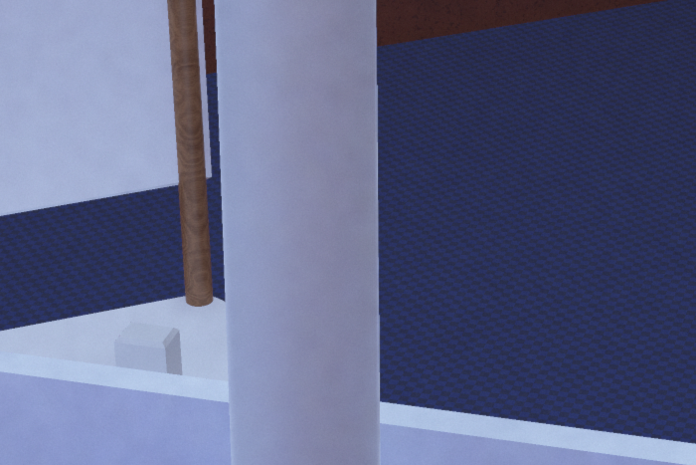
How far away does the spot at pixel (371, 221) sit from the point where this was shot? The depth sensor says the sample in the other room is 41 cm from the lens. about 95.5 cm
